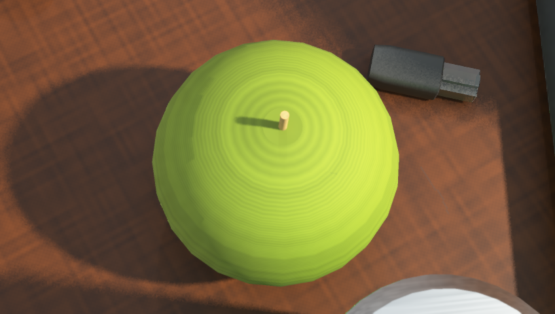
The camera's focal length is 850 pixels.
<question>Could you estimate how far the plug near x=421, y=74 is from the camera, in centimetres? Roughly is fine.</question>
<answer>33 centimetres</answer>
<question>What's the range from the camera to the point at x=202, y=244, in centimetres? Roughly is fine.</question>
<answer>27 centimetres</answer>
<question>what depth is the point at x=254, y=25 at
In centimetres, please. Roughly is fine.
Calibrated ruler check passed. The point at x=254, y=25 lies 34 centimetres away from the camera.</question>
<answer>34 centimetres</answer>
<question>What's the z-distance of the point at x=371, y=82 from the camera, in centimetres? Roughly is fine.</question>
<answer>33 centimetres</answer>
